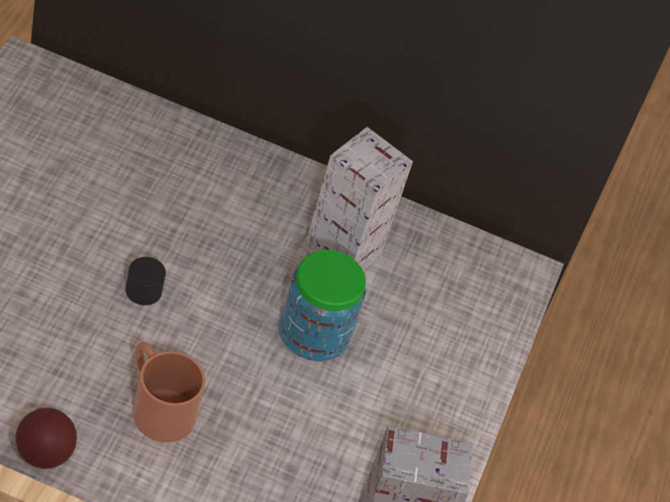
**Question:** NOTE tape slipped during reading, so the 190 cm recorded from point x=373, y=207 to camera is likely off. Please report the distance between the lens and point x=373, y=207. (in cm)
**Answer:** It's about 220 cm away.

